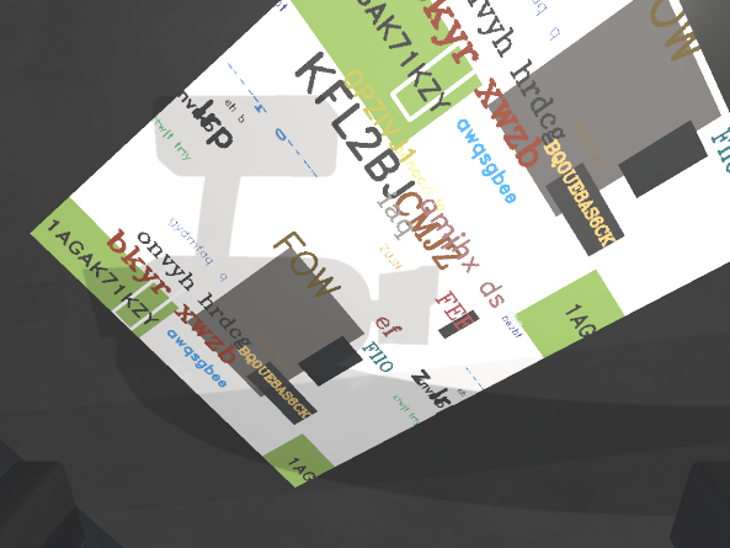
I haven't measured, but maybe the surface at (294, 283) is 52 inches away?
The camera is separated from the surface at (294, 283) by 9.6 inches.
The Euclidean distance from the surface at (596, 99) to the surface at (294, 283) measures 6.4 inches.
